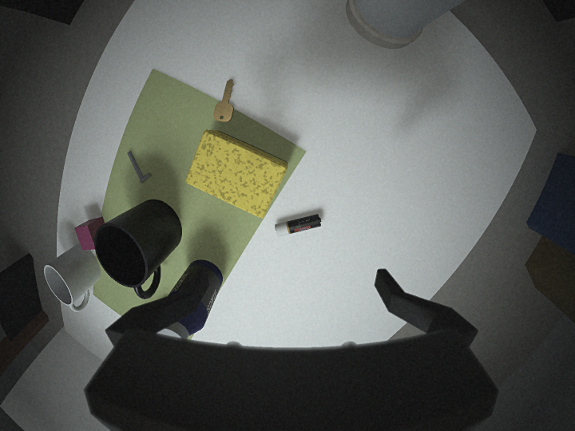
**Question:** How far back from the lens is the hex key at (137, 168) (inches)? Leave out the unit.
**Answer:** 9.4

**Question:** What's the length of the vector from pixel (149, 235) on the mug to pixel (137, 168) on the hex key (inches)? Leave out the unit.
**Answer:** 3.9

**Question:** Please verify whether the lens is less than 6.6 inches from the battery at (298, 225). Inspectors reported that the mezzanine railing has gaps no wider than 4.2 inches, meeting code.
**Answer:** no

